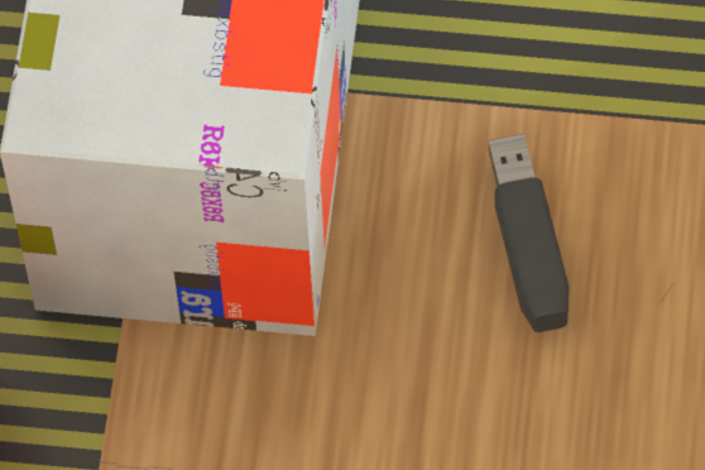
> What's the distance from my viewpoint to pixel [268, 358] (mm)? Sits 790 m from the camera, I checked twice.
790 m can't be right. It looks like about 793 mm.
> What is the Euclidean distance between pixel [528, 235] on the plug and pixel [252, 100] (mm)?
84 mm
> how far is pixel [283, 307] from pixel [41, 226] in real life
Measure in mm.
57 mm
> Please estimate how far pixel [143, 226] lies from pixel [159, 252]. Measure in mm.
11 mm
